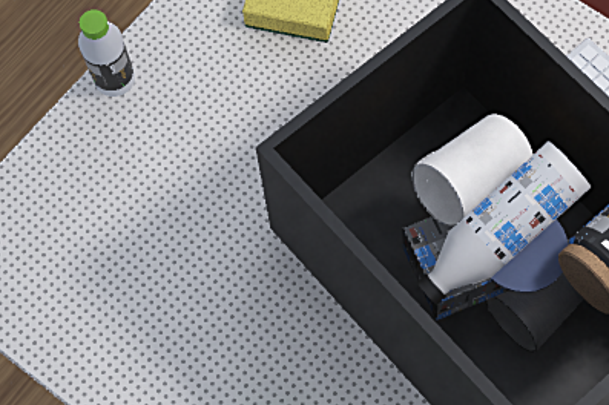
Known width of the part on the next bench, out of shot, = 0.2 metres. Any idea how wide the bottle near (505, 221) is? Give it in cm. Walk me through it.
Distance from the camera ≈ 123.0 cm
Opposite edges: (478, 206), (518, 250)
Size in the image = √((518 − 478)² + (250 − 206)²) = 59 px
Focal length ≈ 1270 px
True size = distance from the camera × size in the image ÷ focal length = 123.0 × 59 ÷ 1270 = 5.7 cm
